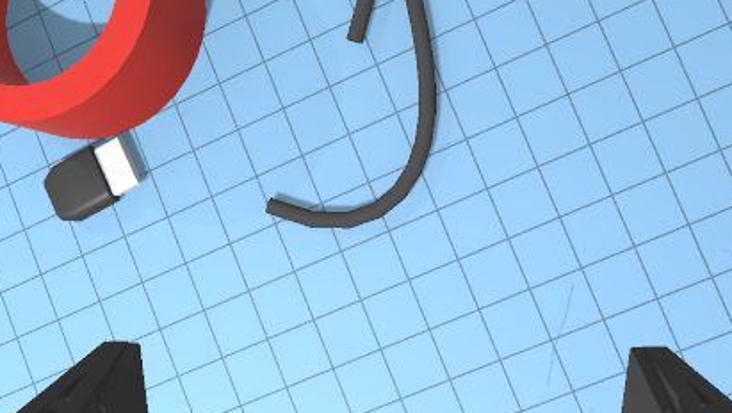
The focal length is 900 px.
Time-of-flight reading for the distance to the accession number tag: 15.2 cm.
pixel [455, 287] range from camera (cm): 33.5
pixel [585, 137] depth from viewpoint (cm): 32.8
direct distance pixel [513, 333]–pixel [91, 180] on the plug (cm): 17.5
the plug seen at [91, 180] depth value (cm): 35.7
